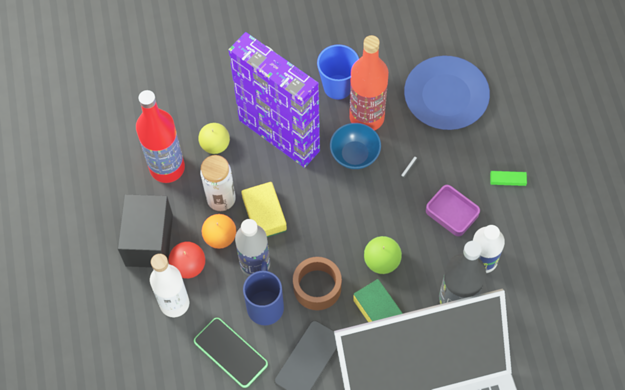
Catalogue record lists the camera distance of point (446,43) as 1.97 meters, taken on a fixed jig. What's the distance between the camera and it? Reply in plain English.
I'll go with the given 1.97 meters.
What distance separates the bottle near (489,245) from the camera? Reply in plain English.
1.71 meters from the camera.
